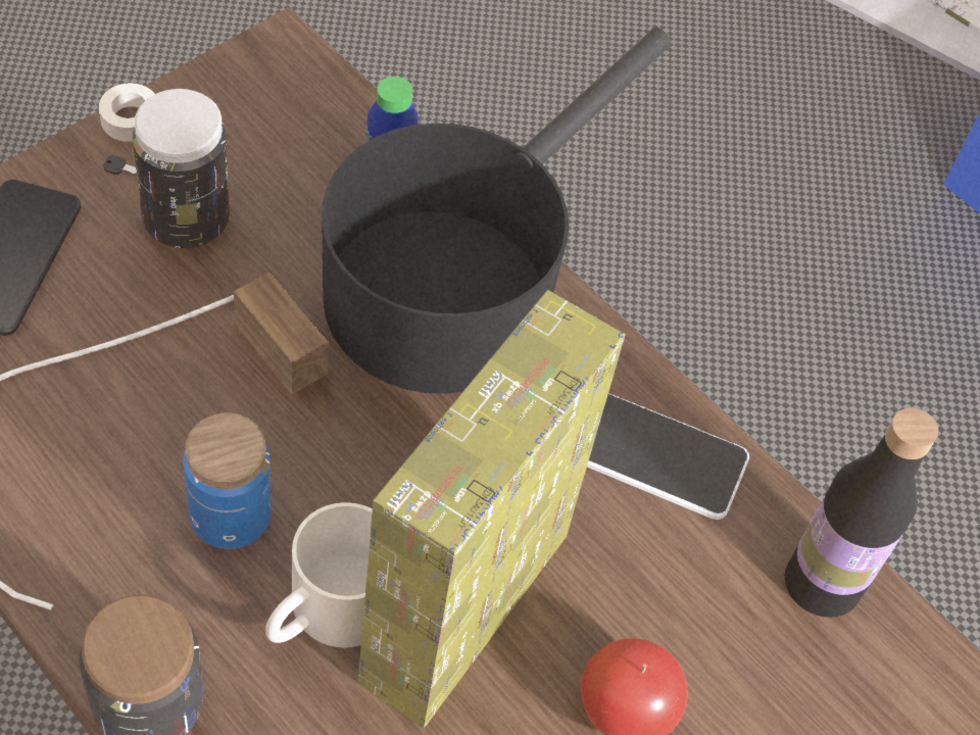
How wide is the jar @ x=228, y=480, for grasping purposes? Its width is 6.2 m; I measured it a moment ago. Roughly 6.2 cm. The 6.2 m figure must have the wrong number or unit.
